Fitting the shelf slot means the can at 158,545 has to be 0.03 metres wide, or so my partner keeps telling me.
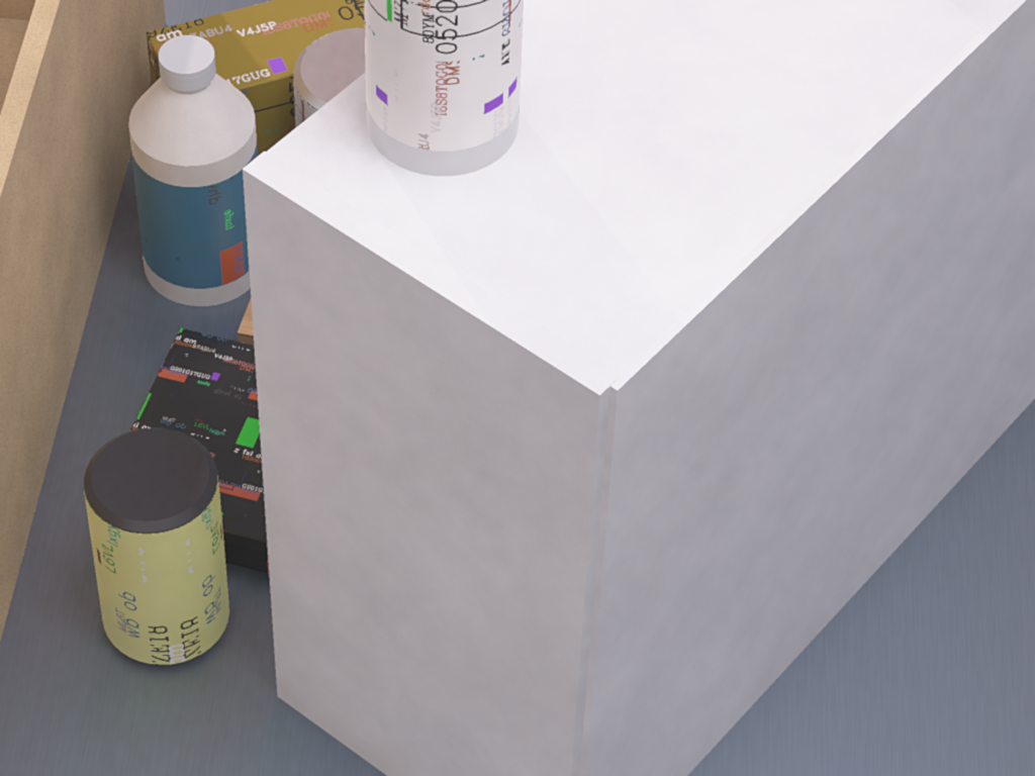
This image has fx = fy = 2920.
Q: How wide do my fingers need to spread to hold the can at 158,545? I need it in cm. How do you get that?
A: Distance from the camera ~ 145.6 cm
Edges: (93, 552), (222, 540)
Size in the image = sqrt((222 - 93)**2 + (552 - 540)**2) = 130 px
Actual size = distance from the camera * size in the image / focal length = 145.6 * 130 / 2920 = 6.5 cm
